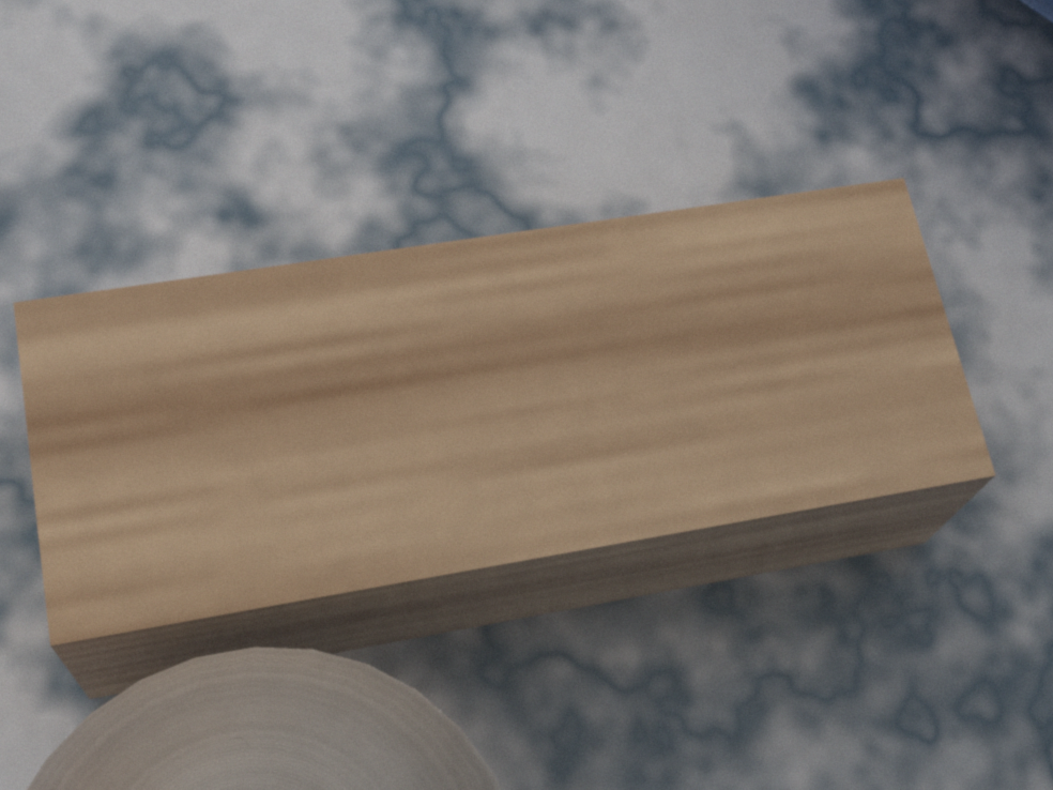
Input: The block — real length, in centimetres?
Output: 13.3cm.
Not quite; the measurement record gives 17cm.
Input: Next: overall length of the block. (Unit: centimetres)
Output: 17cm.
